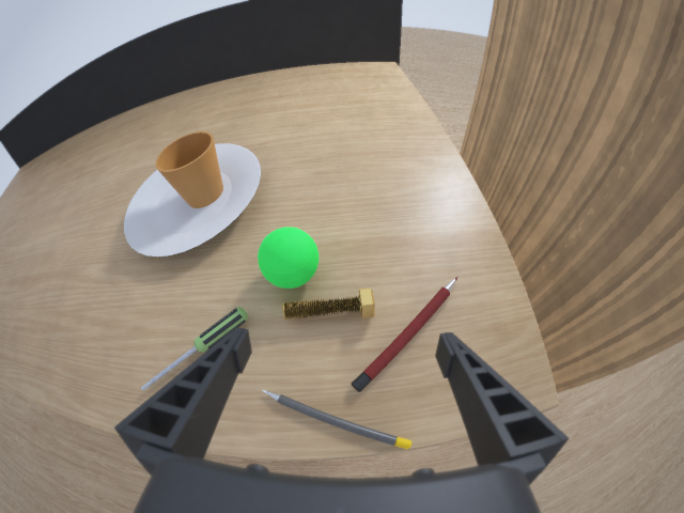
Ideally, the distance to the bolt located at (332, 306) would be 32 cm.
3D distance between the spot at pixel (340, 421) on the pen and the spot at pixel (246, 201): 25.2 cm
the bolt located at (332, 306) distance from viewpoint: 24.3 cm
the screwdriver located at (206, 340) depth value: 23.1 cm
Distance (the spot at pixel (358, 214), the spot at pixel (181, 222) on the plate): 22.6 cm
